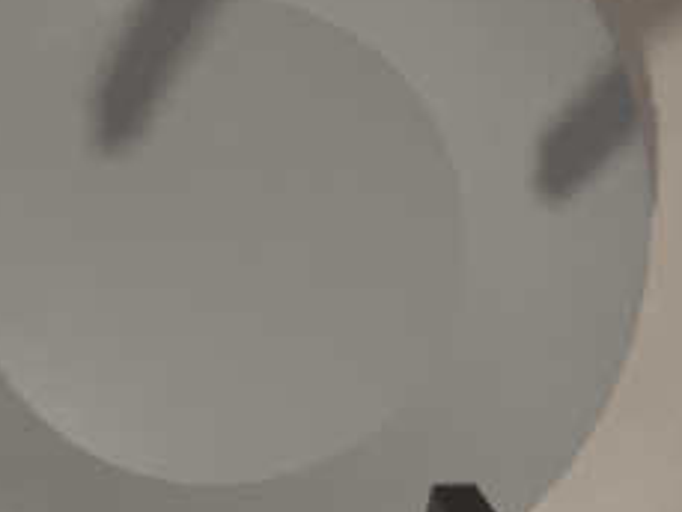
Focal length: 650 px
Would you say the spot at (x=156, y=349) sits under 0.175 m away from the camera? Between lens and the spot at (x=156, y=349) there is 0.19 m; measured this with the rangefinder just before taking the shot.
nope
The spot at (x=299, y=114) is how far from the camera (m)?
0.185 m.
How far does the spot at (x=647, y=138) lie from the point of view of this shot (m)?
The camera is 0.214 m from the spot at (x=647, y=138).
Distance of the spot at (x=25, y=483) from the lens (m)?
0.183 m.
